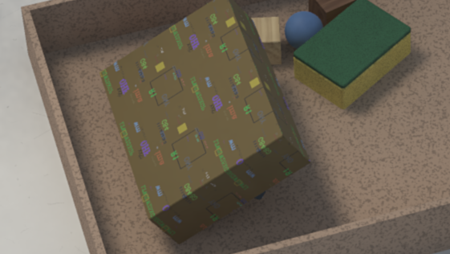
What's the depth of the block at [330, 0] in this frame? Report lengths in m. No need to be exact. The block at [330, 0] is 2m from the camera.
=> 2m
